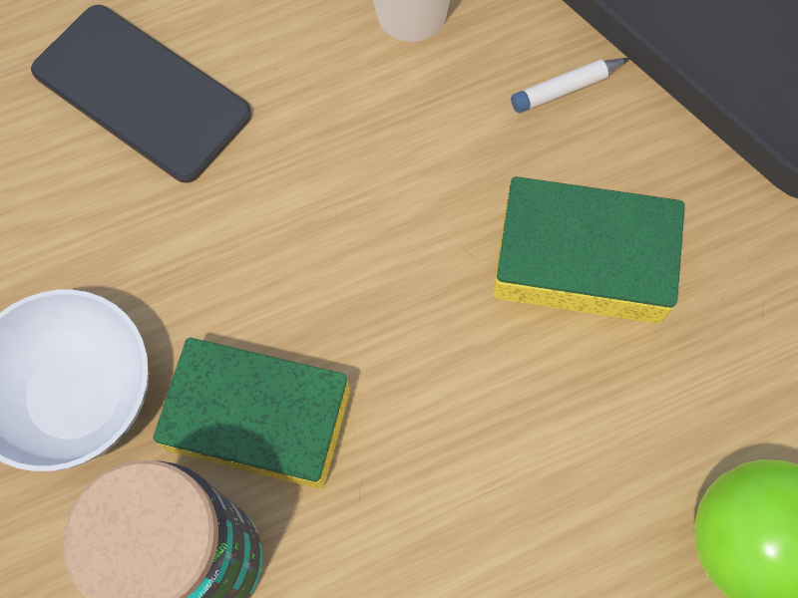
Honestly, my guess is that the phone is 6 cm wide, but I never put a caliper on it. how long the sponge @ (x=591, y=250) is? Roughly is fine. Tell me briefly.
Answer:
Around 11 cm long.
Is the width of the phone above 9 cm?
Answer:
No.
